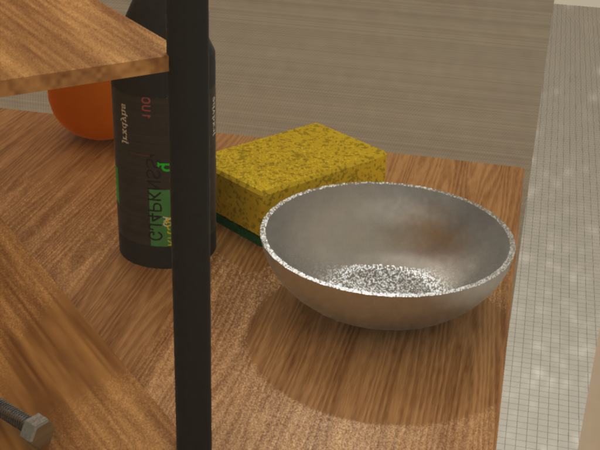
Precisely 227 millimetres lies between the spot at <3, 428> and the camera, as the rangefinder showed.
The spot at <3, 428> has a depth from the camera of 227 millimetres.
